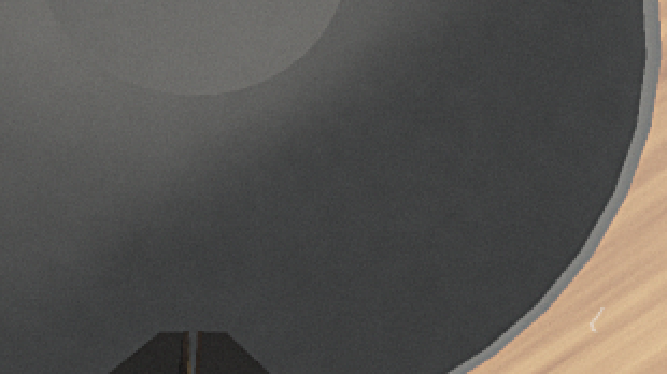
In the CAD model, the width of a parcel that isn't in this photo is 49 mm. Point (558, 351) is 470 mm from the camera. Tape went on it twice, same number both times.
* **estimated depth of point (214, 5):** 382 mm.
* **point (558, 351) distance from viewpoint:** 470 mm.
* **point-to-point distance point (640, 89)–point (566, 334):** 176 mm.
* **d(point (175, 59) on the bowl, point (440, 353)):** 119 mm.
